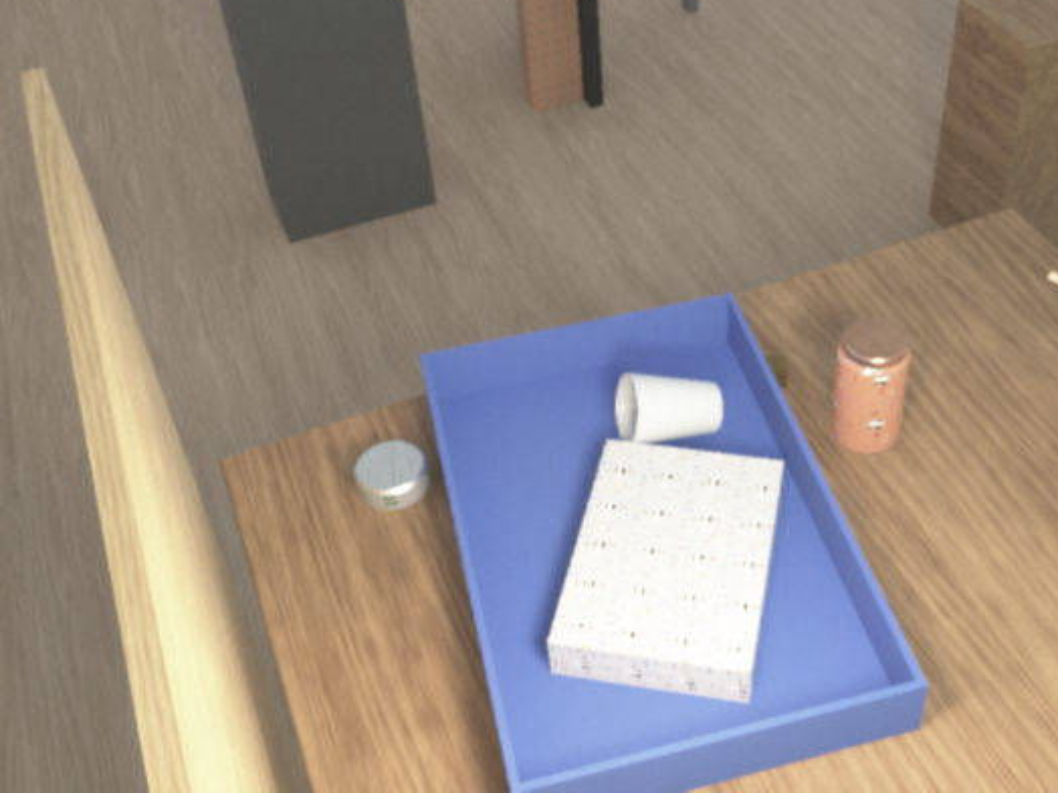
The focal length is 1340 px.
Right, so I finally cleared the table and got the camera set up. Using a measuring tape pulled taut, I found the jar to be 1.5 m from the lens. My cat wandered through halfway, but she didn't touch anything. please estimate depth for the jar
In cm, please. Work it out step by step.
Depth ≈ 150.0 cm (given)
Answer: 150.0 cm
